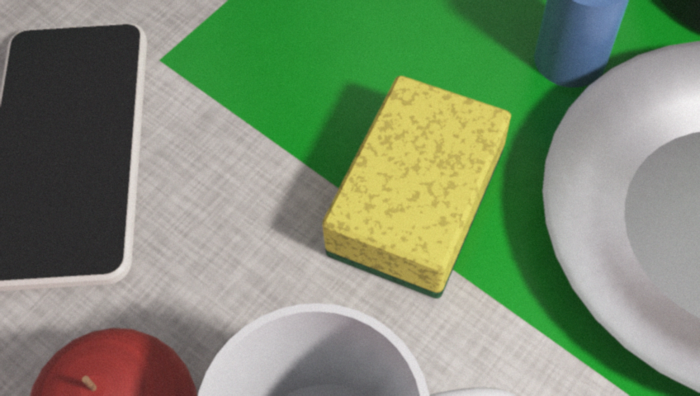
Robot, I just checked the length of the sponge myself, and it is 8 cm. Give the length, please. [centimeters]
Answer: 8 cm.
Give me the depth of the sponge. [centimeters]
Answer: About 35 cm.
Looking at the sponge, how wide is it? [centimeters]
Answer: About 5 cm.
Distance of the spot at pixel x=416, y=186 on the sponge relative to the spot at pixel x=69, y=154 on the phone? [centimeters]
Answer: About 15 cm.
